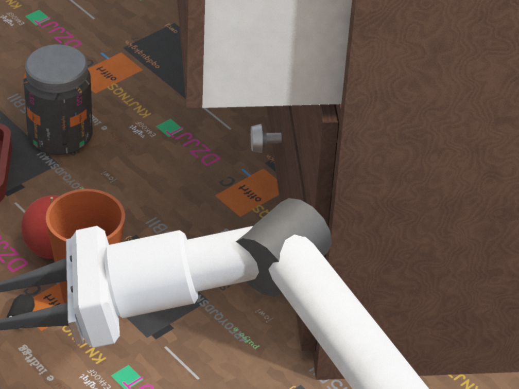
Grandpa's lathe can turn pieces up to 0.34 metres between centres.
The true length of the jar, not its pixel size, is 0.11 metres.
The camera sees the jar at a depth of 1.56 metres.
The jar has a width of 0.07 metres.
